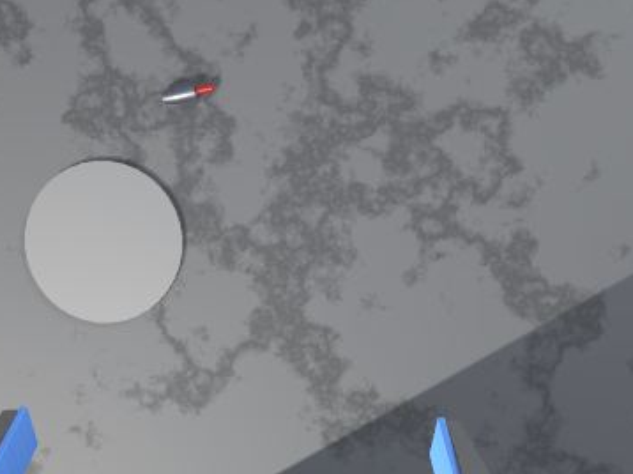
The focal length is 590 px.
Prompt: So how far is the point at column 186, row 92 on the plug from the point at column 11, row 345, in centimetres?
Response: 19.6

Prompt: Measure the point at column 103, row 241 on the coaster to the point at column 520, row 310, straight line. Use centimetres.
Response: 25.9

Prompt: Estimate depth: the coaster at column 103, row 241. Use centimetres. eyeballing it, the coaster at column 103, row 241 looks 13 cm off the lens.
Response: 36.1

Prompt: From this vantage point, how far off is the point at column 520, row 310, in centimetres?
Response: 36

